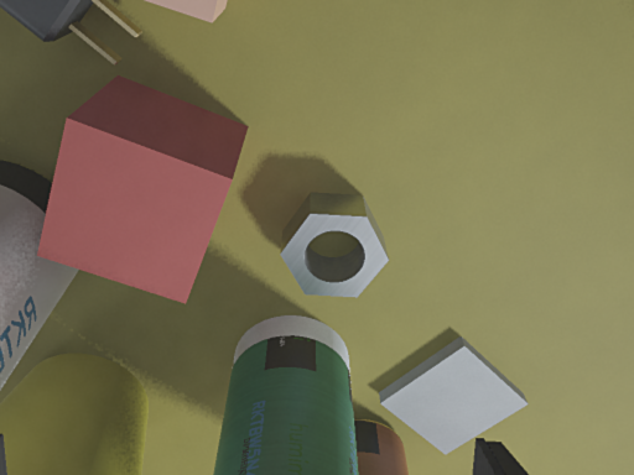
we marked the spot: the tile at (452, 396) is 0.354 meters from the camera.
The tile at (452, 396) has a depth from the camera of 0.354 meters.
